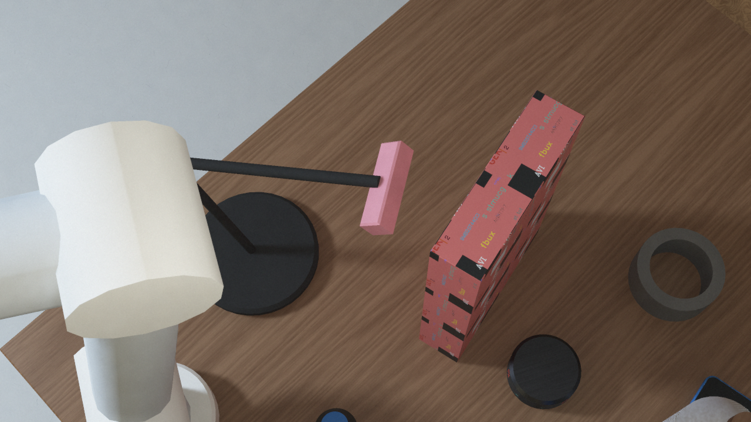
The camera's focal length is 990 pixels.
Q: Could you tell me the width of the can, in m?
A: 0.084 m
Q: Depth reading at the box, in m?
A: 0.92 m
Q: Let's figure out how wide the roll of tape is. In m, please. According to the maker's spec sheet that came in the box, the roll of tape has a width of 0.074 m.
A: 0.074 m
